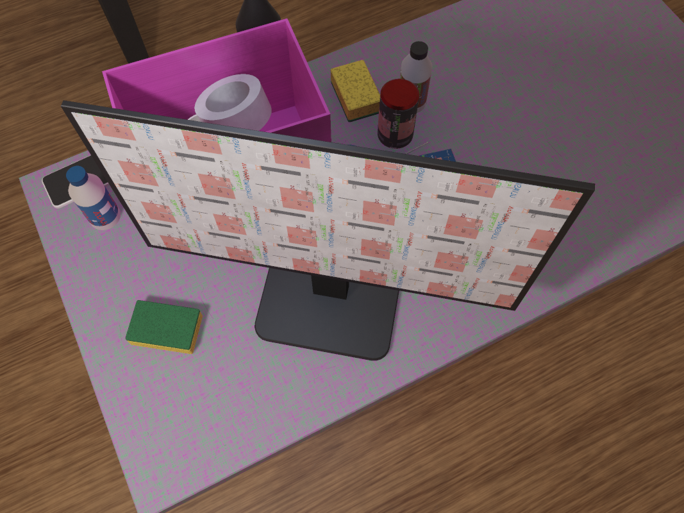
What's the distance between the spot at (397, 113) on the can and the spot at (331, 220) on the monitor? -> 372 mm.
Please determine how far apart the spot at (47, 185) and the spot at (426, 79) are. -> 698 mm.
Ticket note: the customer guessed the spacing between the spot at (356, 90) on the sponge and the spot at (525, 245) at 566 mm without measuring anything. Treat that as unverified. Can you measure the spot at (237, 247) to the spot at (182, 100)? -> 335 mm.
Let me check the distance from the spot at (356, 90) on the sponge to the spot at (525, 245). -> 564 mm.
